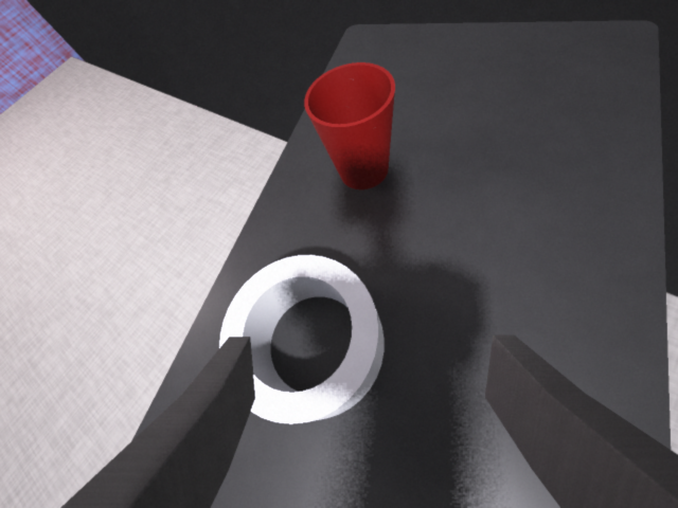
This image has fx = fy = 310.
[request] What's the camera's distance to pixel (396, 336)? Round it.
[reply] approx. 0.24 metres
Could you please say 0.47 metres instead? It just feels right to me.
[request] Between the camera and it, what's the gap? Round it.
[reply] approx. 0.24 metres
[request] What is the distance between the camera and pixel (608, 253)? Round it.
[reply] approx. 0.23 metres
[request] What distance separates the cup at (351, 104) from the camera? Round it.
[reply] approx. 0.28 metres
